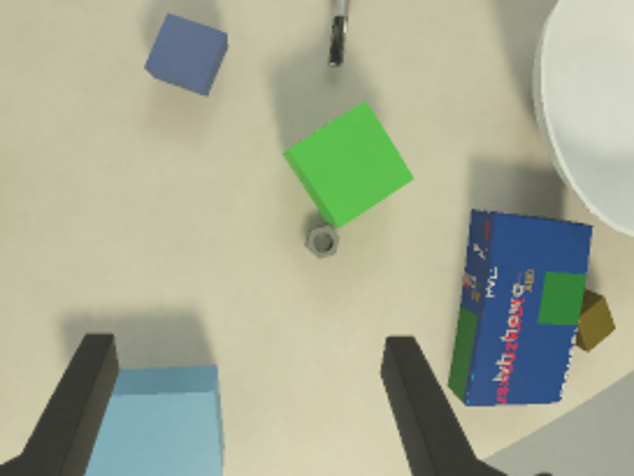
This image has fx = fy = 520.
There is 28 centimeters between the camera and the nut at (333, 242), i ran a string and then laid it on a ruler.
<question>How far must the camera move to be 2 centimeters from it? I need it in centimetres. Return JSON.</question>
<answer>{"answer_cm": 26}</answer>
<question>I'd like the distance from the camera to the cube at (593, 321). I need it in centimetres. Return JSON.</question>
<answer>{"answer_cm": 29}</answer>
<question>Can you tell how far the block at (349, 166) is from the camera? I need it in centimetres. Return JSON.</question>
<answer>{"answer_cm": 24}</answer>
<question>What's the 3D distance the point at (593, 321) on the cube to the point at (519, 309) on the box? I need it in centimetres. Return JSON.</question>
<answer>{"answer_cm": 6}</answer>
